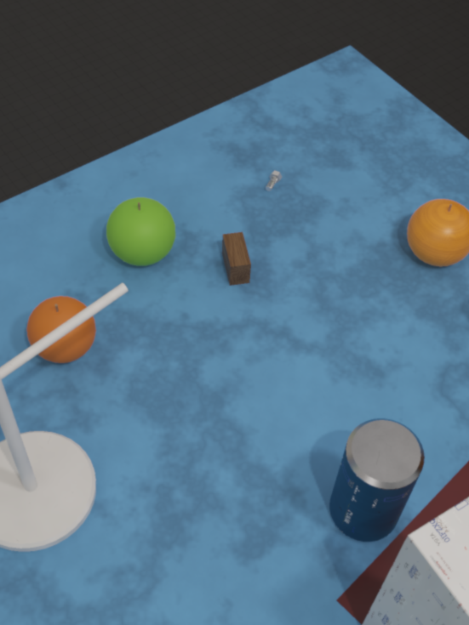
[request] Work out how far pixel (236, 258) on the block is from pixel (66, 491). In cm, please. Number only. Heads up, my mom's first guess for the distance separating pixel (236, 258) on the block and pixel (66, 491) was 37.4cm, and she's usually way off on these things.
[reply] 31.3
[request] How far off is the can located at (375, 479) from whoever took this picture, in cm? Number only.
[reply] 69.8
